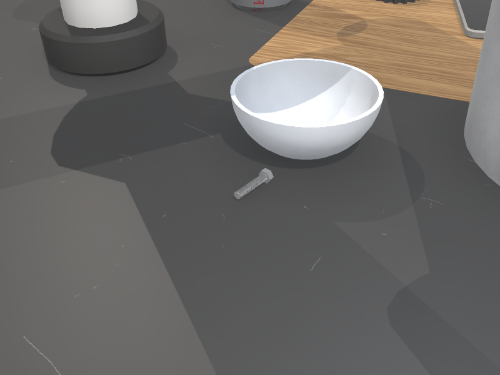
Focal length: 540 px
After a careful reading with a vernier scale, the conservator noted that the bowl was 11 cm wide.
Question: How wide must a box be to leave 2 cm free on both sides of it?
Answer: 15 cm.

